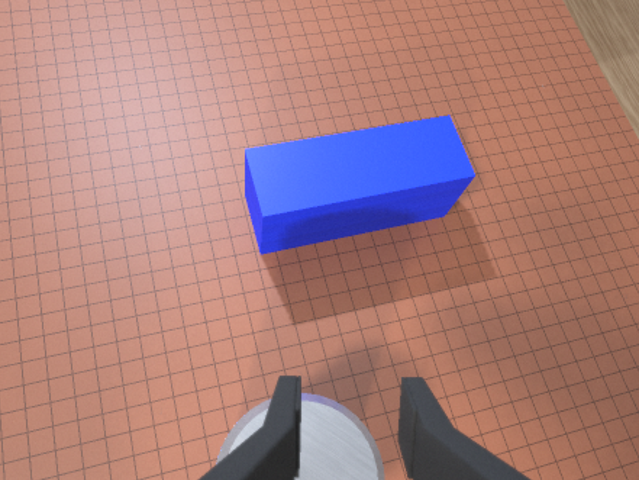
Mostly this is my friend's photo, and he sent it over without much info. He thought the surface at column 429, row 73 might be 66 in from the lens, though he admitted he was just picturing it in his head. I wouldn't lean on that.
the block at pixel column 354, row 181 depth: 13 in.
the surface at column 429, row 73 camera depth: 18 in.
